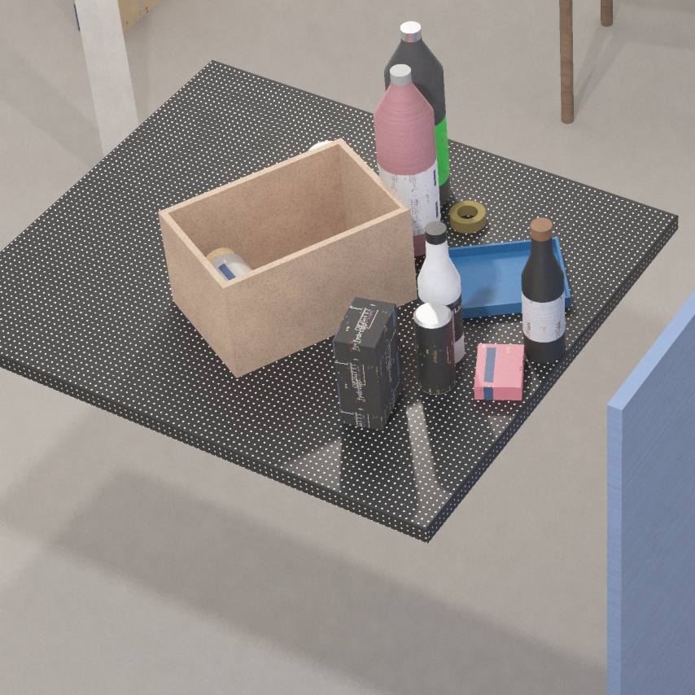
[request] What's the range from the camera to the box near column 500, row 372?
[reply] Roughly 3.27 m.
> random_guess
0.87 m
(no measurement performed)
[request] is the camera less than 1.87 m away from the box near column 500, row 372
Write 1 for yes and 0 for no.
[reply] 0
